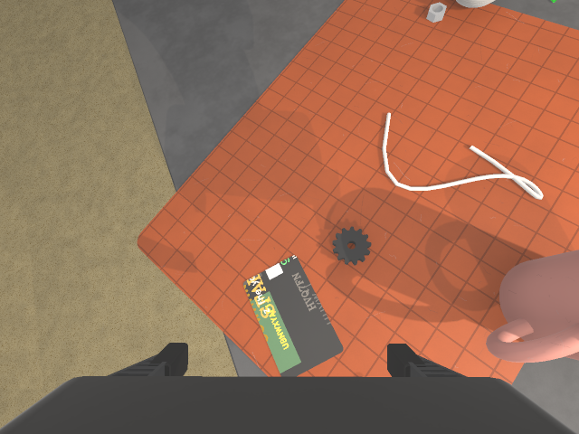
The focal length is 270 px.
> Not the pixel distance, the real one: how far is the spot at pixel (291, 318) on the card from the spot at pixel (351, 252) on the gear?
~7.4 centimetres
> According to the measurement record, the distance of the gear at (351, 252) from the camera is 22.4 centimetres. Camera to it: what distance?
22.4 centimetres, as you mentioned.
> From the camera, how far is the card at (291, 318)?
Depth: 22.4 centimetres.
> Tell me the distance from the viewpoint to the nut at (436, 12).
The camera is 29.4 centimetres from the nut at (436, 12).
